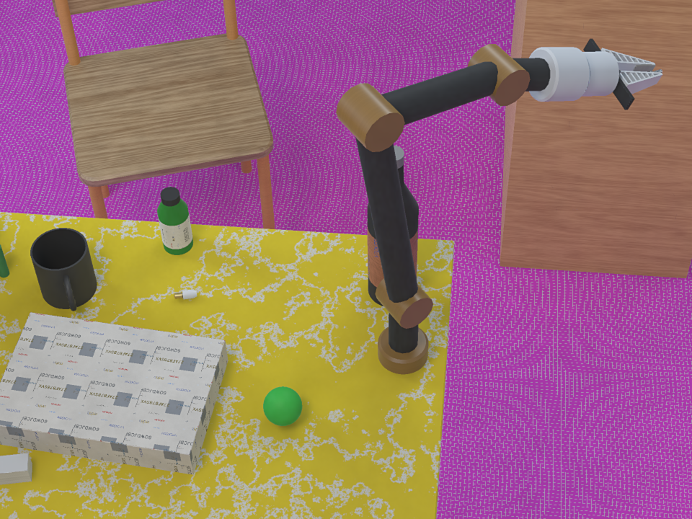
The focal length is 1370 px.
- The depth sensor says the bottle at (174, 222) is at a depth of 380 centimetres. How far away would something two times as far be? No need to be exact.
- 760 centimetres
